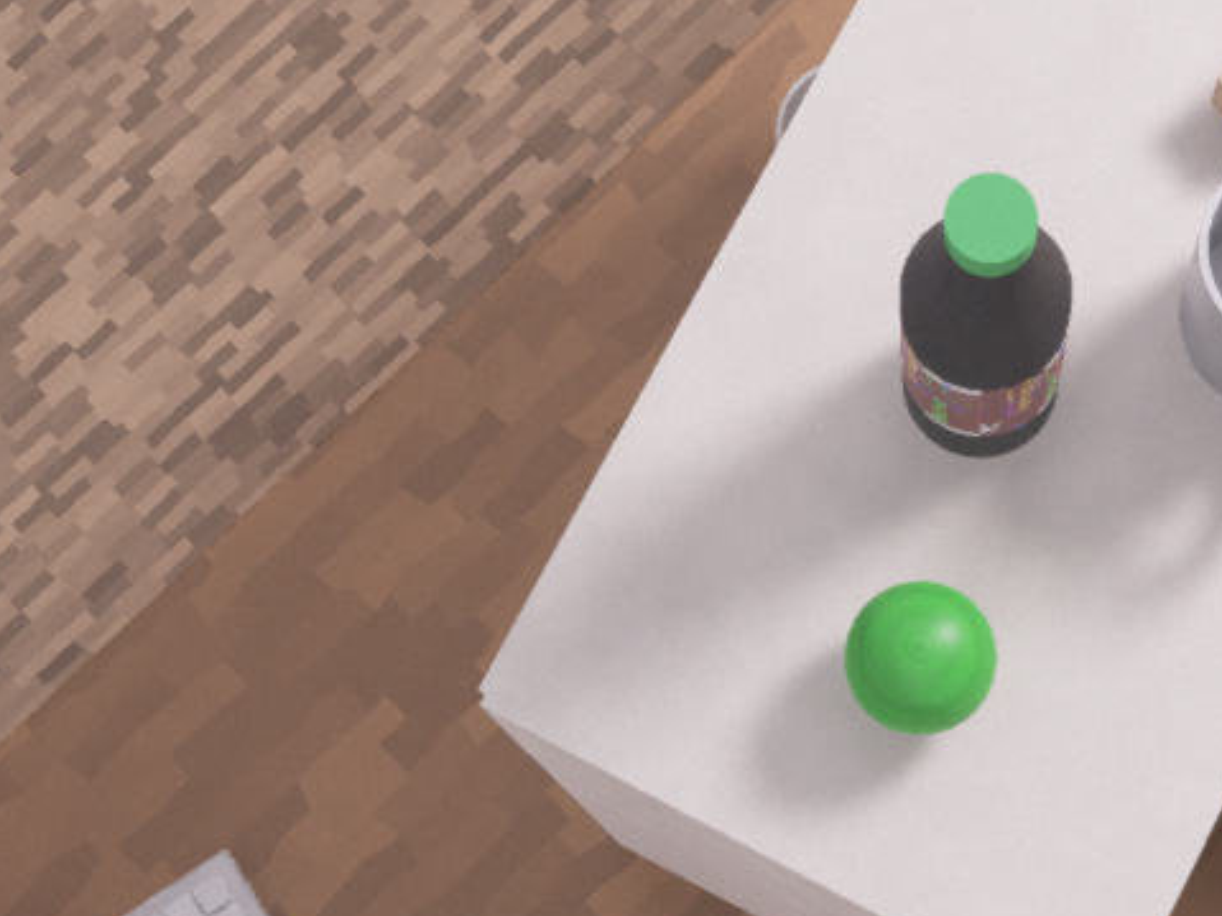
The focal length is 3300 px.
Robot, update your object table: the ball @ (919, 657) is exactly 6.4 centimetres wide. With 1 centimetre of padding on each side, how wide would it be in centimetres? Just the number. 8.4
